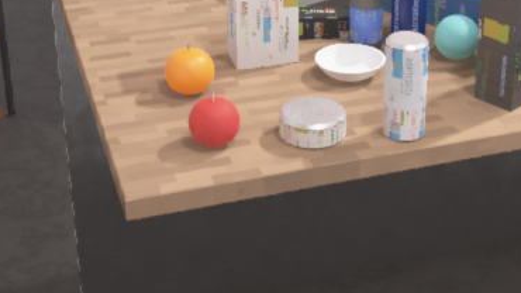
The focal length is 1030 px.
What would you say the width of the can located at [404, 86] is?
My estimate is 0.05 m.
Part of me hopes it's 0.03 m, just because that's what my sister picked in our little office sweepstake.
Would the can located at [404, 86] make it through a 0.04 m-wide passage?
nope
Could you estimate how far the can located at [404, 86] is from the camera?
1.27 m or so.
